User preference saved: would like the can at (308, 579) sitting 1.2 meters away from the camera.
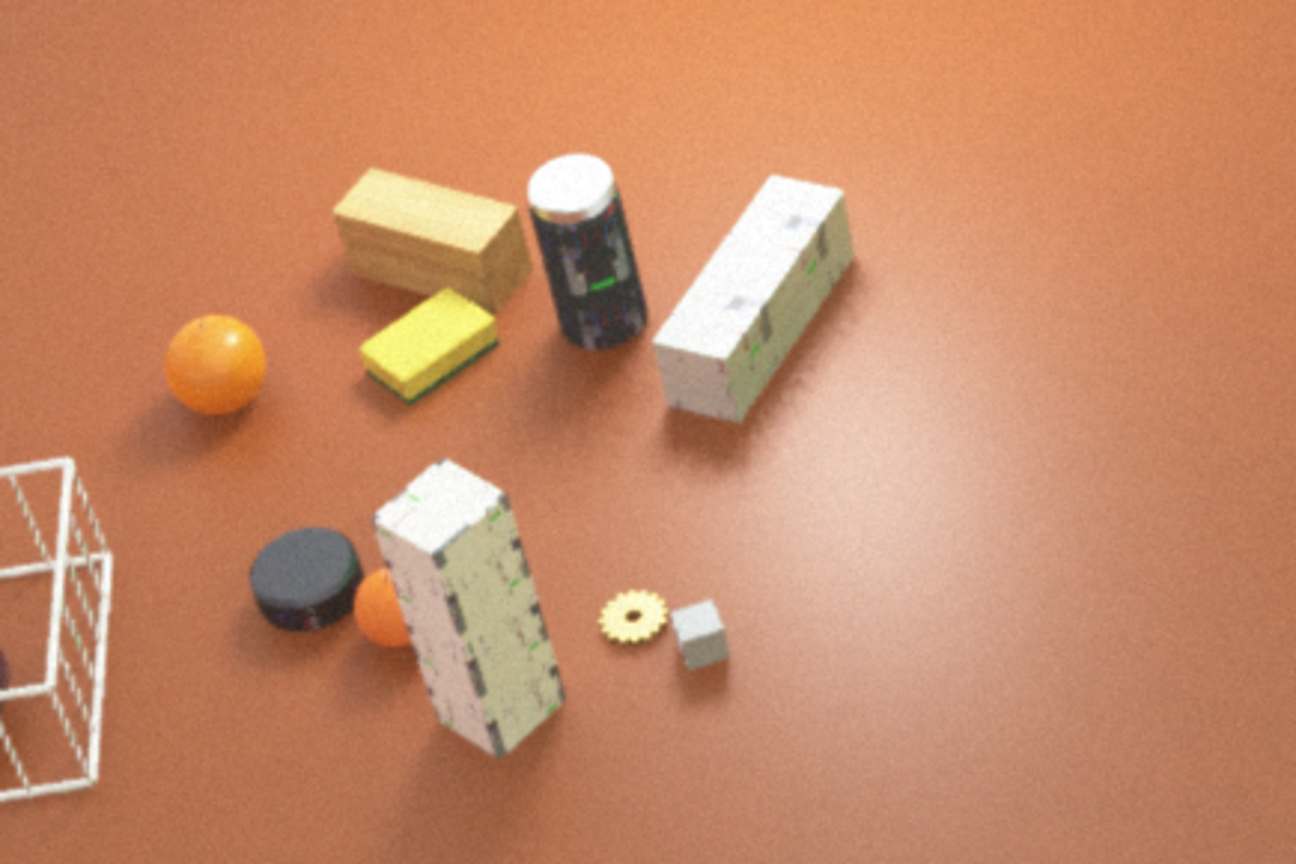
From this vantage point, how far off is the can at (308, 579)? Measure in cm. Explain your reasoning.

Physical span: about 8.3 cm
Edges: (254, 596), (359, 562)
Apparent span = sqrt((359 - 254)^2 + (596 - 562)^2) = 110 px
Focal length: about 3590 px
Depth = focal length * physical span / apparent span = 3590 * 8.3 / 110 = 270.9 cm
